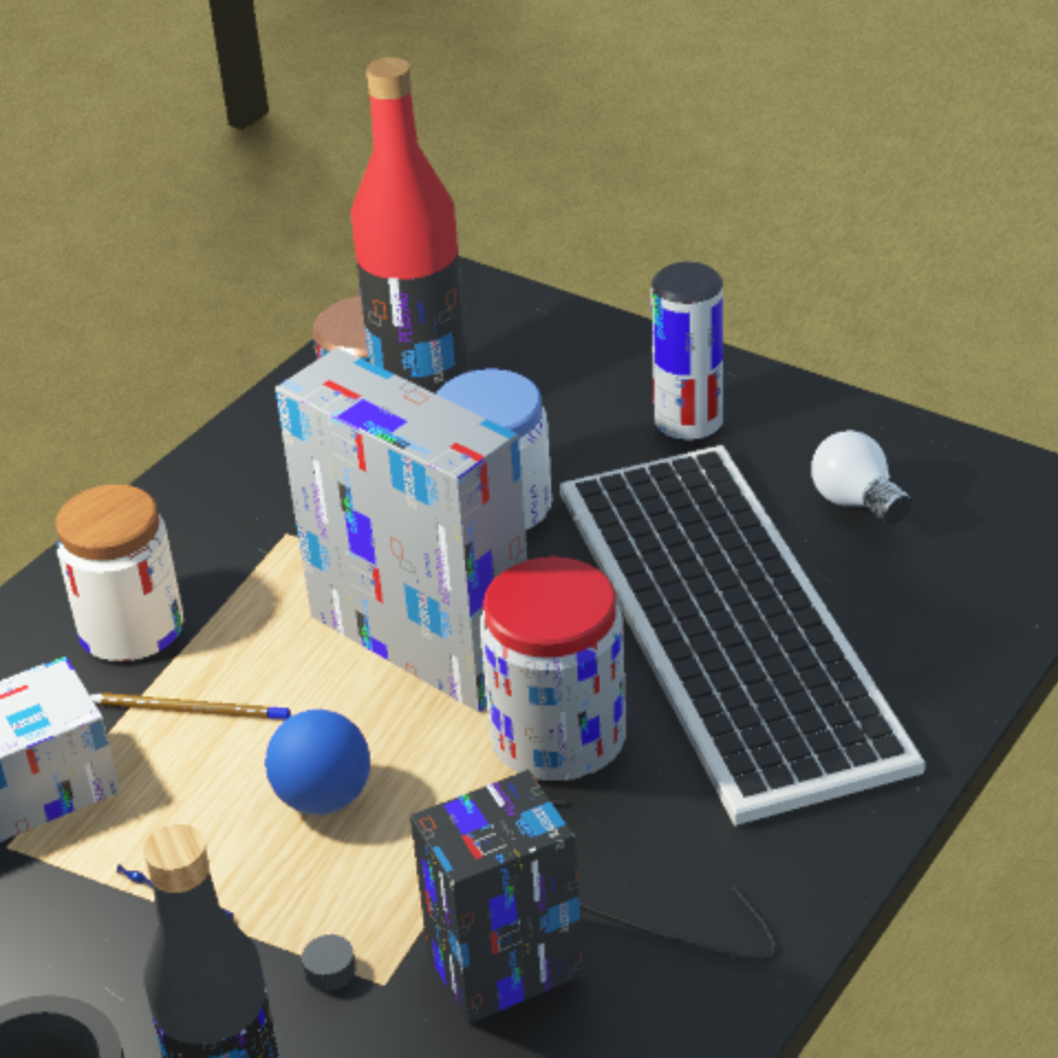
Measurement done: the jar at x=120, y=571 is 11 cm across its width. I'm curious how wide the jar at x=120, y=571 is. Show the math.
Actual size ≈ 11.0 cm (from the question)
There's nothing to calculate: the width is 11.0 cm.
